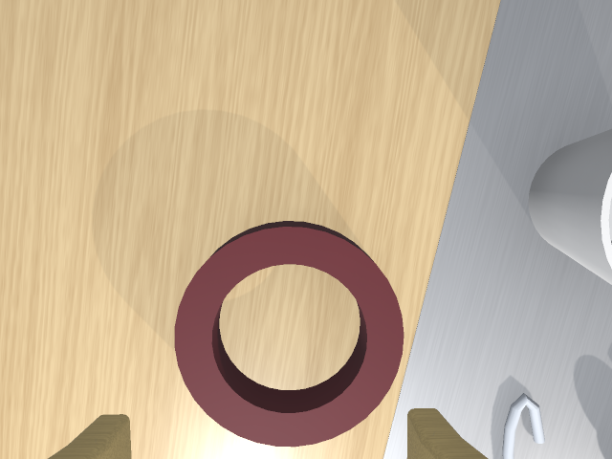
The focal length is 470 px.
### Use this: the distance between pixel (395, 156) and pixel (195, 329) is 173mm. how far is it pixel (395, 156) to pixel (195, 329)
No need to estimate: it's 173mm.

